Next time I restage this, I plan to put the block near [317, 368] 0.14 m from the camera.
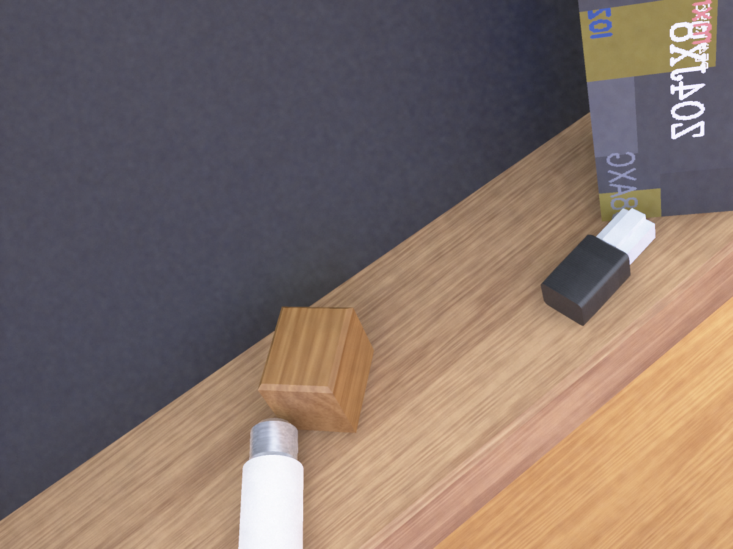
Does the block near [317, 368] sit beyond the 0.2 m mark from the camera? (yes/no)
yes
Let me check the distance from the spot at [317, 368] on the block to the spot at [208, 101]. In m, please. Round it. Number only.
0.08
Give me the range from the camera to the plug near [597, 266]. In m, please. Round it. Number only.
0.28
